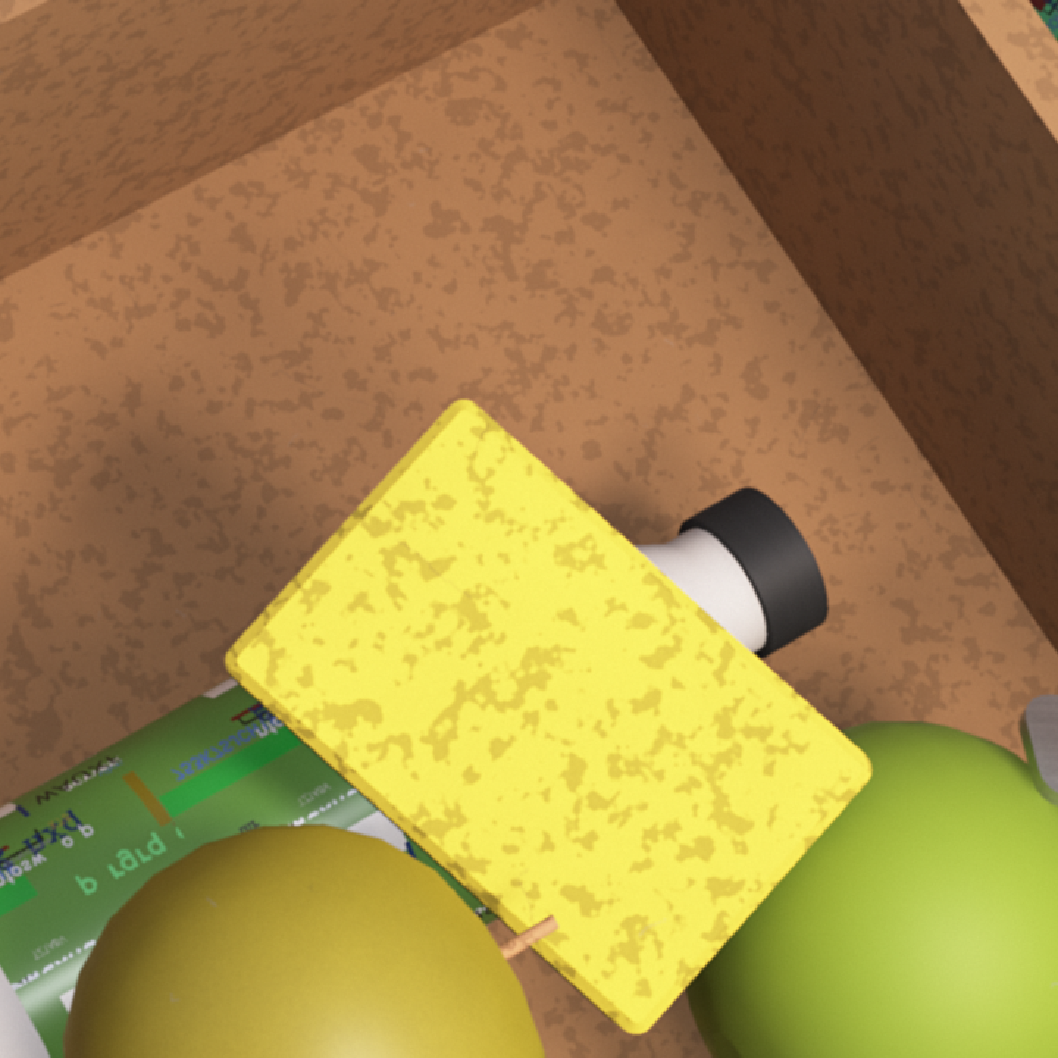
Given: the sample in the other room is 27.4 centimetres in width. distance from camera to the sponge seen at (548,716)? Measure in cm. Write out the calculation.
True size: about 6.1 cm
Endpoints: (426, 852), (671, 580)
Apparent size = sqrt((671 - 426)^2 + (852 - 580)^2) = 366 px
Focal length: about 3560 px
Distance from the camera = focal length * true size / apparent size = 3560 * 6.1 / 366 = 59.3 cm
